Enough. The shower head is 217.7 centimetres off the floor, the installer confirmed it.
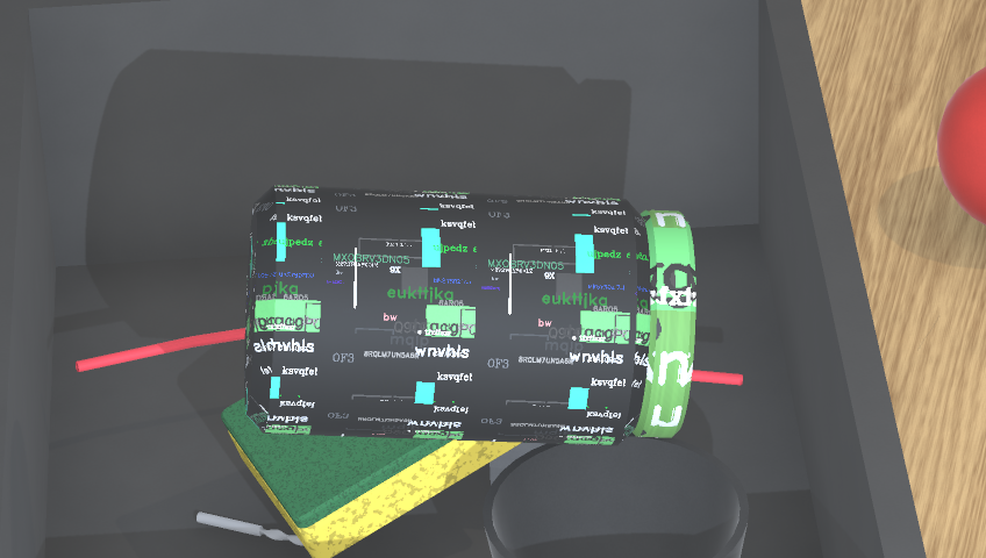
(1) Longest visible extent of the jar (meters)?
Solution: 0.15 metres
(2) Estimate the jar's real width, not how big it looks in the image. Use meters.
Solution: 0.08 metres
